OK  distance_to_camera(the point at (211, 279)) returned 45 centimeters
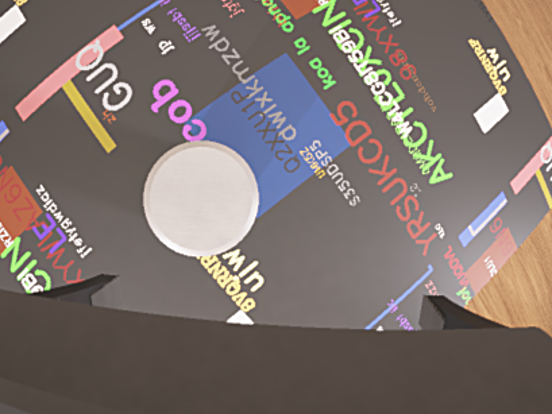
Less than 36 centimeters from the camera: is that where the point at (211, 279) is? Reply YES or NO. NO.
